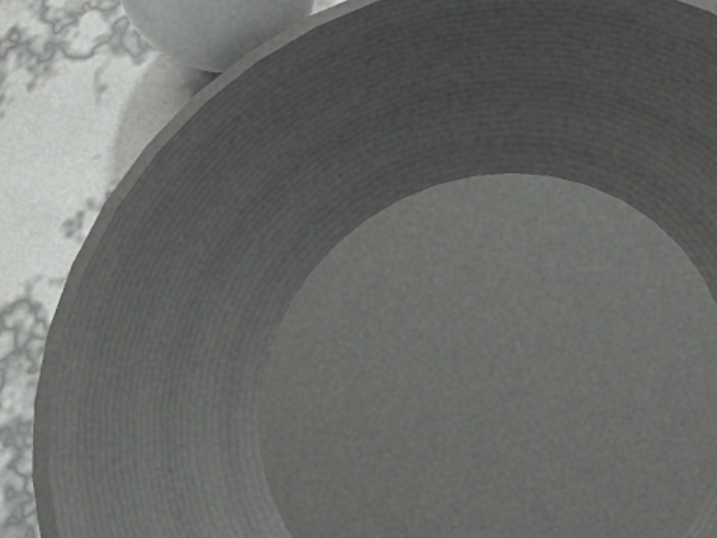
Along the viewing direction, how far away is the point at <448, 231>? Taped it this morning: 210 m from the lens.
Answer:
Roughly 210 mm. The 210 m figure must have the wrong number or unit.
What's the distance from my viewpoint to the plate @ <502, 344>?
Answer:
197 mm
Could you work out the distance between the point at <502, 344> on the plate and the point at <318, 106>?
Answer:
57 mm
